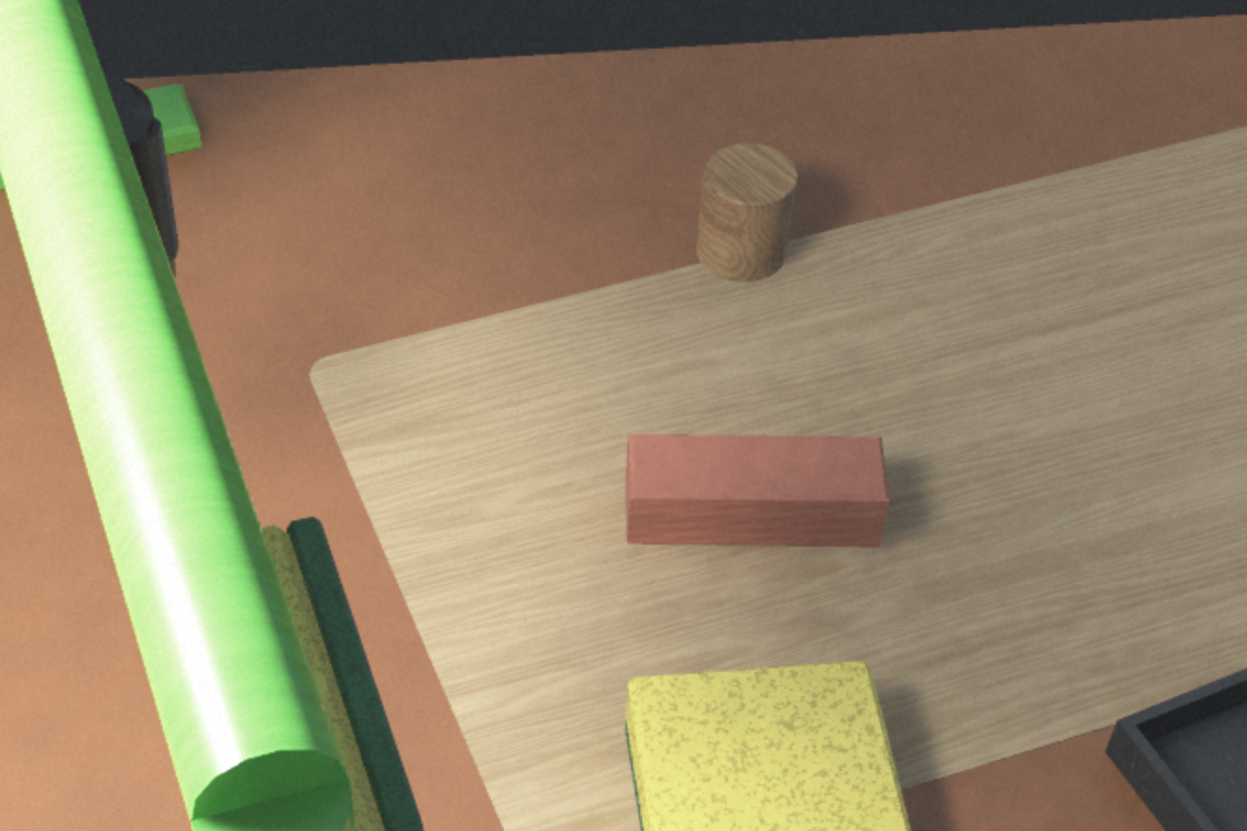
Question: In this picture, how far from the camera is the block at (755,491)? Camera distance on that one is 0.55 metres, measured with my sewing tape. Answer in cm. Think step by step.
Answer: Distance from the camera ≈ 55.0 cm (as stated)
There's nothing to calculate: the depth is 55.0 cm.
